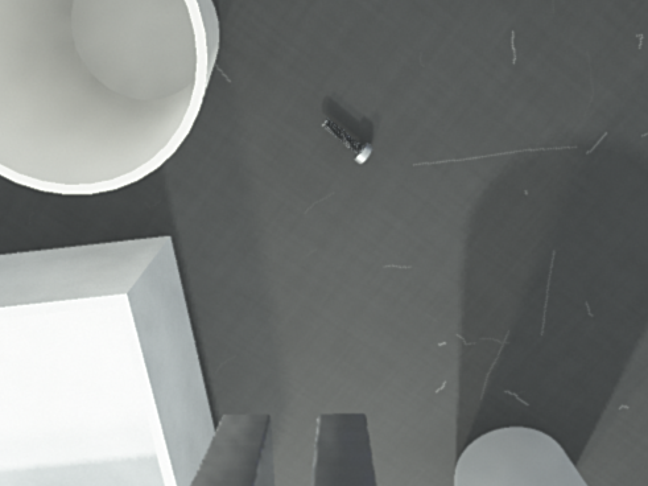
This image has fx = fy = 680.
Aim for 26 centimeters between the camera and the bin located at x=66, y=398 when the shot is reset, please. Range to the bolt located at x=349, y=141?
29 centimeters.

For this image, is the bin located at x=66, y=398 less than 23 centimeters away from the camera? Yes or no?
No.

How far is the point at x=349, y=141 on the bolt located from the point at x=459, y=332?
11 centimeters.

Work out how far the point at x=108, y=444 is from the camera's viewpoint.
36 centimeters.

